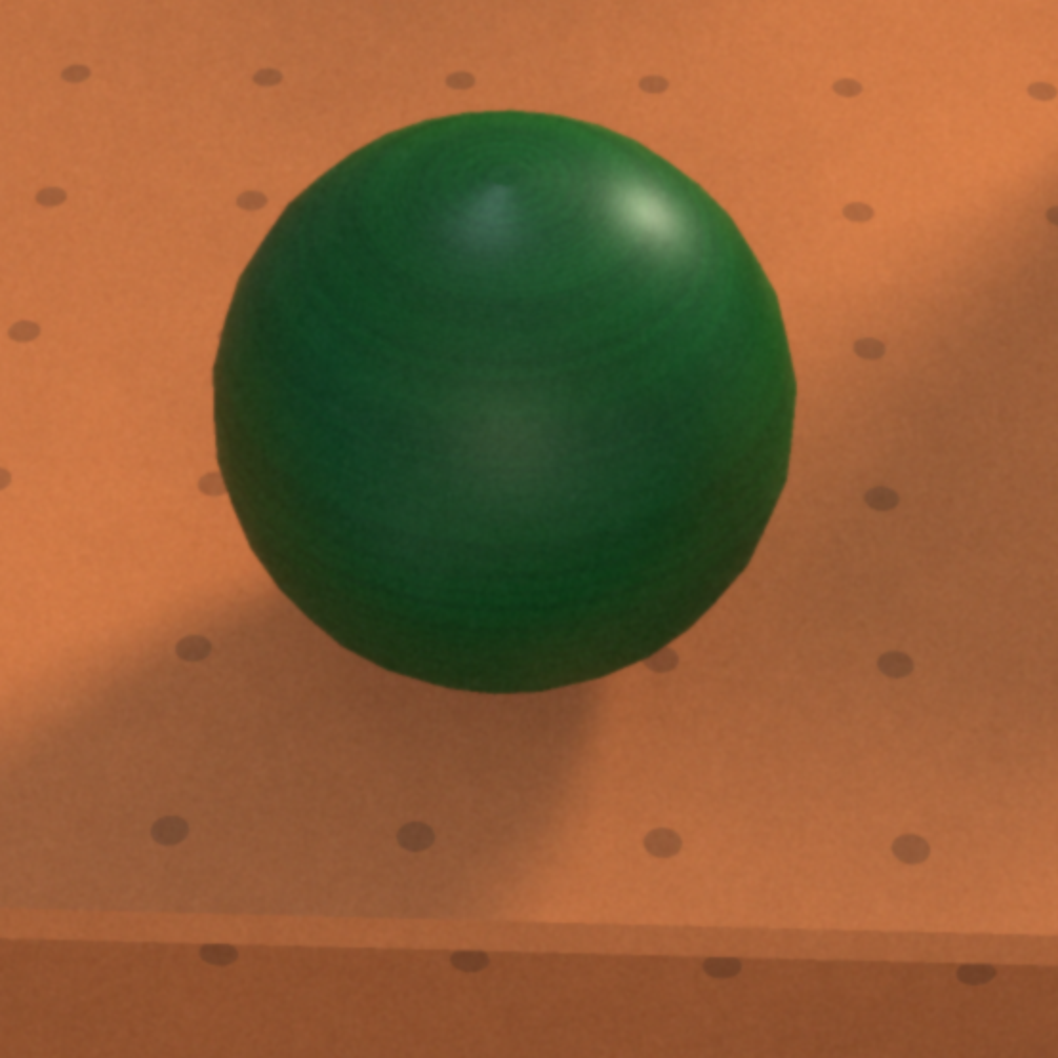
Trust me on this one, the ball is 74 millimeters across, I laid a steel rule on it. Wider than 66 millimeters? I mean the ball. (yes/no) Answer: Yes
